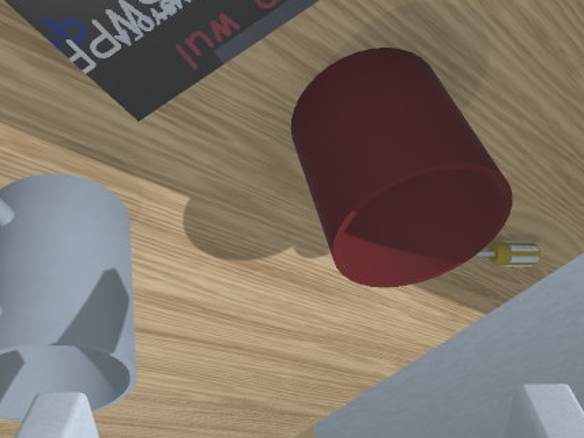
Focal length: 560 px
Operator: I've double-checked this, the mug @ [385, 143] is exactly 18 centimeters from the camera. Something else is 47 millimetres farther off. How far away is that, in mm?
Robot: 227
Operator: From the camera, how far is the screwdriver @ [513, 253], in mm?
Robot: 324
